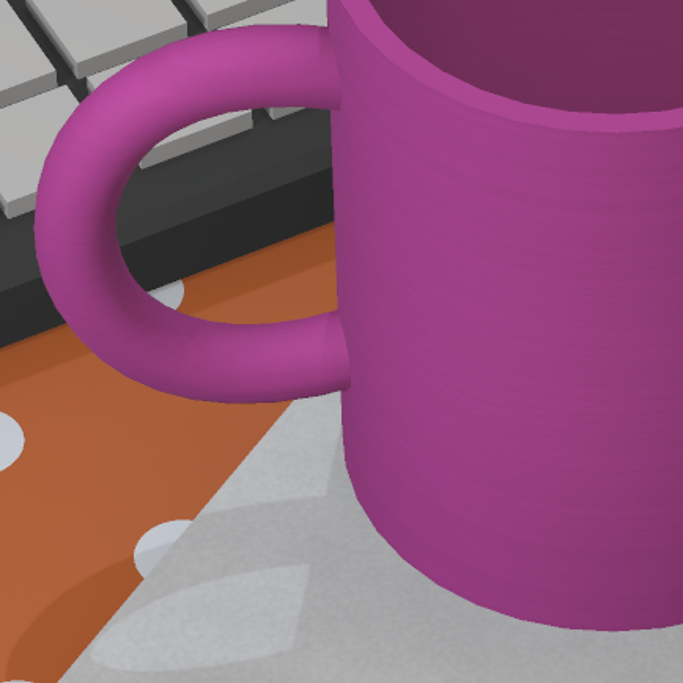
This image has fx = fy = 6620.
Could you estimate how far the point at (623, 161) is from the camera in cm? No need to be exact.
75 centimetres
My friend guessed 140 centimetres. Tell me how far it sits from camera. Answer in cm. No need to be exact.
75 centimetres
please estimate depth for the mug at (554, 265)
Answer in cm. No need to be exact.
77 centimetres
